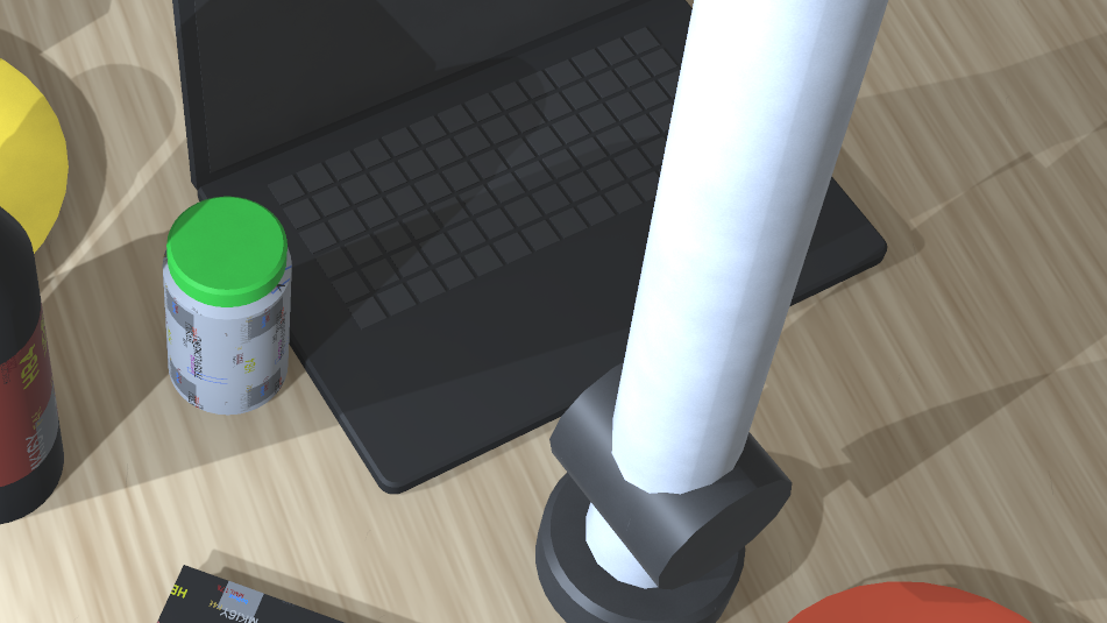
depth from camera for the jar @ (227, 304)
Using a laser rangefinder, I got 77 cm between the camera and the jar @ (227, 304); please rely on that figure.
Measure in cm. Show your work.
Distance from the camera = 77.0 cm (your figure)
So the depth is 77.0 cm.
